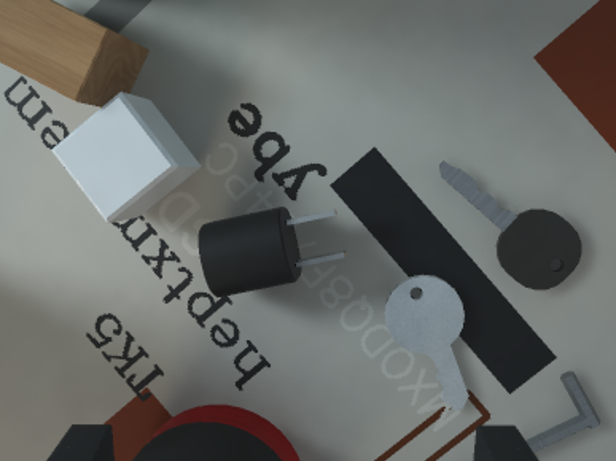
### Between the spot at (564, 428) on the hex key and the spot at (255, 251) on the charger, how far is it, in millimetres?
Somewhere around 111 millimeters.

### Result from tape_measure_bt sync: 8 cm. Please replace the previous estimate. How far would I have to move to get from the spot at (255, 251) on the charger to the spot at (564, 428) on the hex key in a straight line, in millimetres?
That's given as 80 millimeters.

